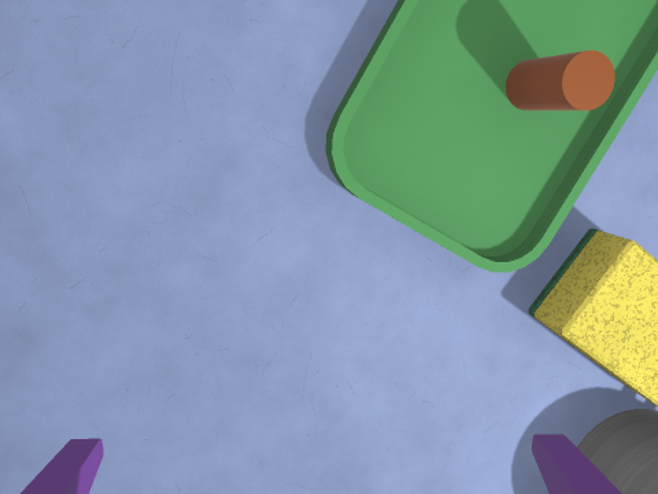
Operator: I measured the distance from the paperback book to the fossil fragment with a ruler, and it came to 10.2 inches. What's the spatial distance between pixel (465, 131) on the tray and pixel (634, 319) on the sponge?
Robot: Somewhere around 5.5 inches.
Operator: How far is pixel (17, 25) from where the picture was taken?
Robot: Pixel (17, 25) sits about 10.6 inches away.
